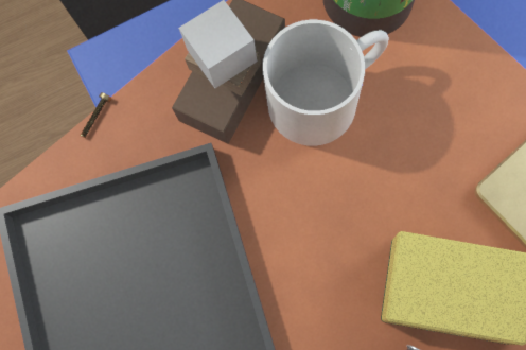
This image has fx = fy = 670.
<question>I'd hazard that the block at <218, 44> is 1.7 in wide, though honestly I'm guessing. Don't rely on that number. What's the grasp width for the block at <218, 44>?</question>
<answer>around 1.9 in</answer>
